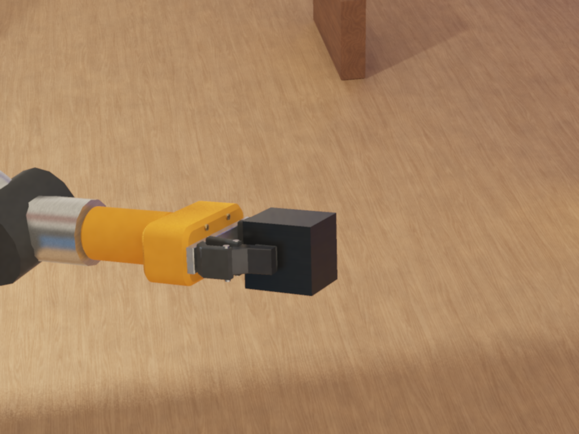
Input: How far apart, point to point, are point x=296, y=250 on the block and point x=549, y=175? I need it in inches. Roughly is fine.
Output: approx. 82in
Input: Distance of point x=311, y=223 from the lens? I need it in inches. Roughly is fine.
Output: approx. 34in
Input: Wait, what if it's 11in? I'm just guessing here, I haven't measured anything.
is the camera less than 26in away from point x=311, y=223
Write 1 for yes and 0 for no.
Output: 0
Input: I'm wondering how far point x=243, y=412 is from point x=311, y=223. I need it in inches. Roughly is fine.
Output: approx. 53in
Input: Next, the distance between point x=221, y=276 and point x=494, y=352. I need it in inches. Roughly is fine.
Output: approx. 60in
